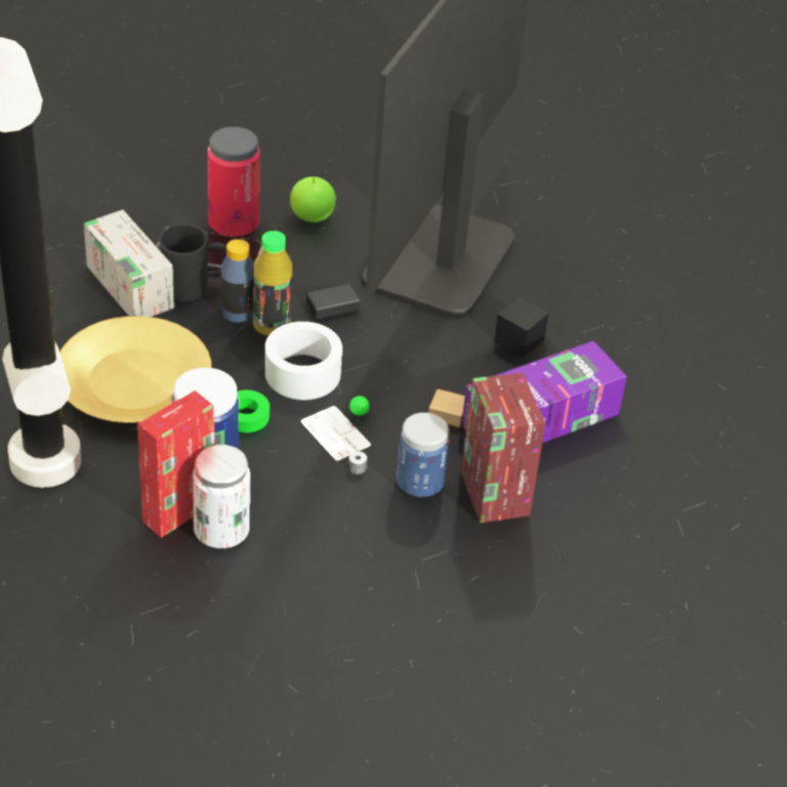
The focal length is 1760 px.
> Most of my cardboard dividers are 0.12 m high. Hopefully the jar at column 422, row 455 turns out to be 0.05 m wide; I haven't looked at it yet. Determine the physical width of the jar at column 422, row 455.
0.06 m
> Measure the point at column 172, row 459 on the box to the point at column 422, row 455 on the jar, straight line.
0.31 m
